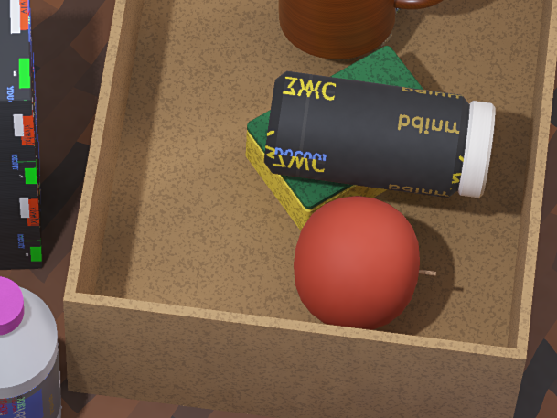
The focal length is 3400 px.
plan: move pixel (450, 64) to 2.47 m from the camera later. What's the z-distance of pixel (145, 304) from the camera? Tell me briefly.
The camera is separated from pixel (145, 304) by 1.9 m.
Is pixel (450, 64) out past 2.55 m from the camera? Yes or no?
No.
